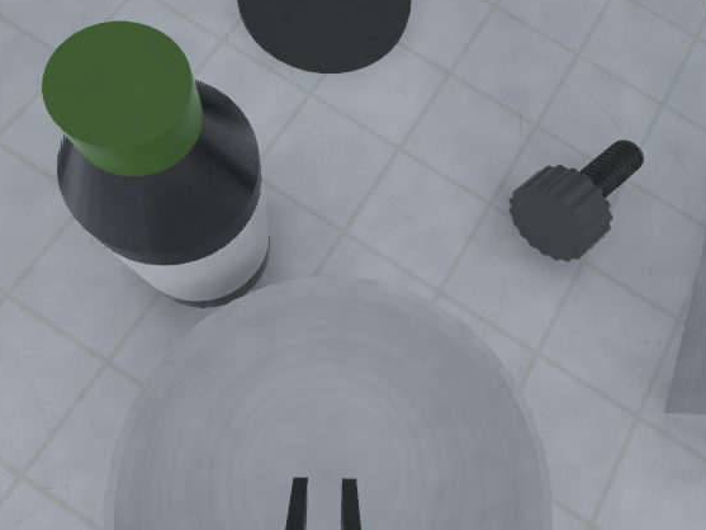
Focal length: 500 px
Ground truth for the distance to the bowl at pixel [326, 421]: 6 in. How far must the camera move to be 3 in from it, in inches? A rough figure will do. 3
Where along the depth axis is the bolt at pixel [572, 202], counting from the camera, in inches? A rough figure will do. 6
